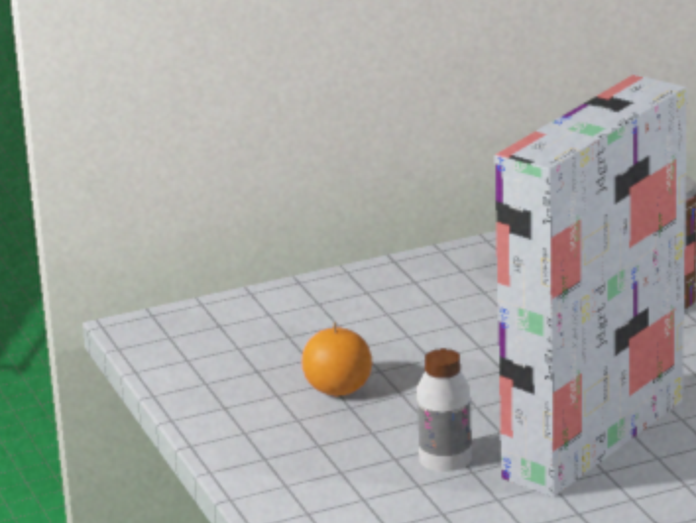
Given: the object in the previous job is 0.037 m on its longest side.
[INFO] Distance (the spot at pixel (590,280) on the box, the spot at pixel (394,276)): 0.45 m
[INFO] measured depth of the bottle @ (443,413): 2.31 m
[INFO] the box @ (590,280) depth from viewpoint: 2.25 m
